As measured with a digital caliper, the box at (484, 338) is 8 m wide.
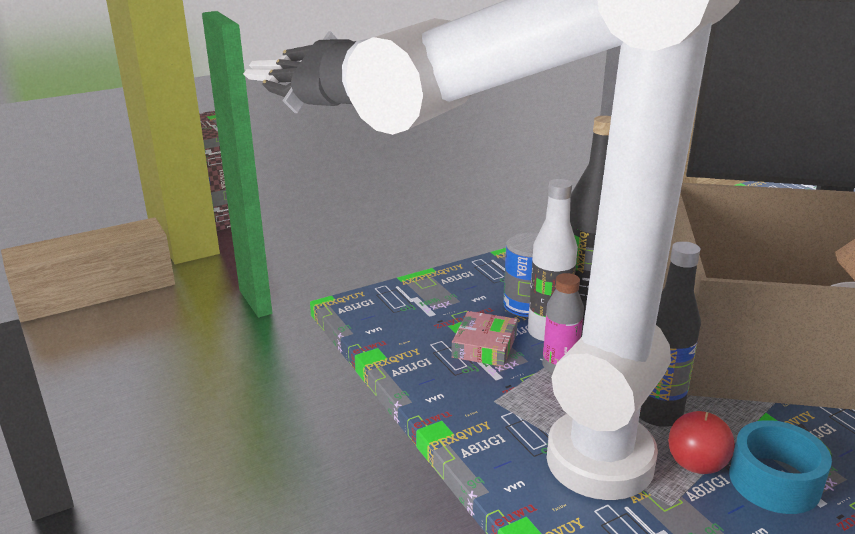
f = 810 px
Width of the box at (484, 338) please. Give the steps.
8 m can't be right, so I'll go by the picture.
Distance ≈ 111.0 cm
Edges: (456, 333), (512, 343)
Size in pixels = √((512 - 456)² + (343 - 333)²) = 57 px
Real size = distance × size in pixels / focal length = 111.0 × 57 / 810 = 7.8 cm
